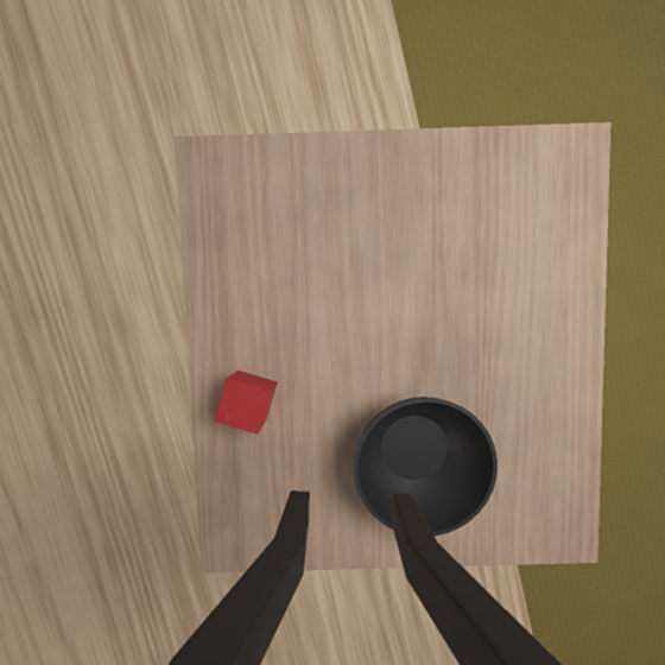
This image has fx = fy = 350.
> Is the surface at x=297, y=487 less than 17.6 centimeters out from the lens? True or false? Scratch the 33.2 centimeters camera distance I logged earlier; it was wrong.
false
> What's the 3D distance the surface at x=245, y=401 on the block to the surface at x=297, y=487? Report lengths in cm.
roughly 9.2 centimeters
